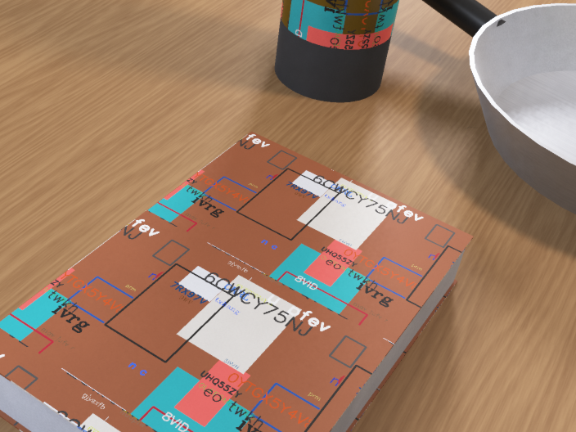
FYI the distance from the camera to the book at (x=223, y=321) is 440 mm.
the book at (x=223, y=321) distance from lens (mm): 440
